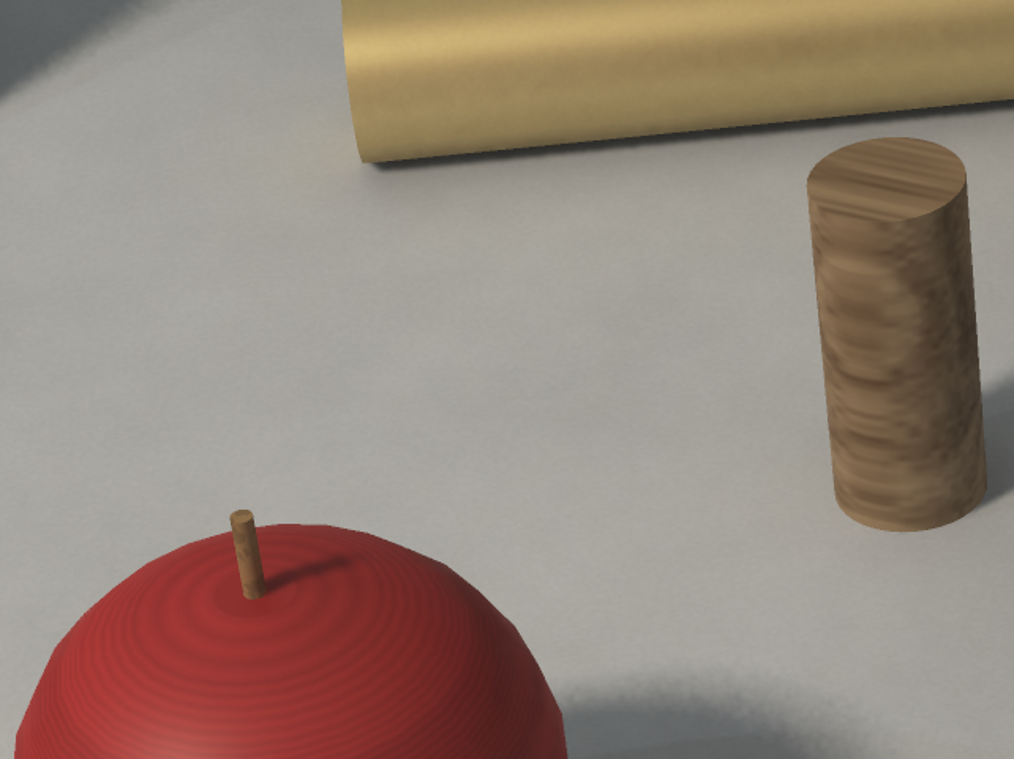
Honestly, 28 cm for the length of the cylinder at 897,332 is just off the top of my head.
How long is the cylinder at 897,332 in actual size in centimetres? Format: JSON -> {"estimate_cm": 5}
